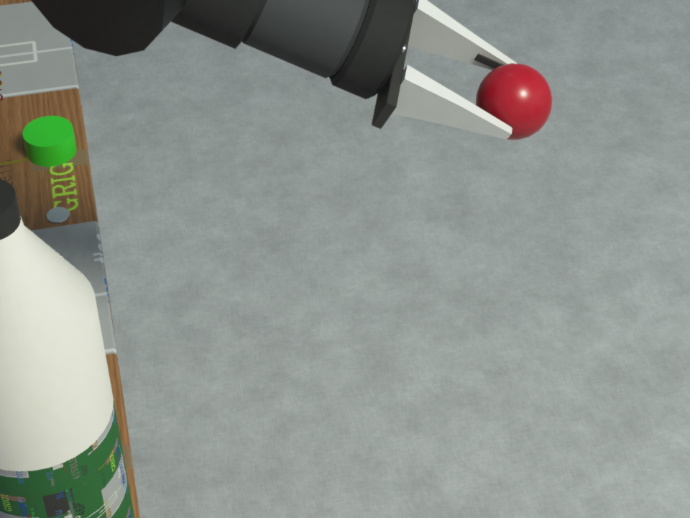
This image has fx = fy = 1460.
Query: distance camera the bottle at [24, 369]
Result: Roughly 73 cm from the viewpoint.
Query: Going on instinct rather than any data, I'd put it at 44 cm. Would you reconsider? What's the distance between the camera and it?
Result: It's roughly 73 cm from the lens.
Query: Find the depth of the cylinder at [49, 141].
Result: Roughly 120 cm.
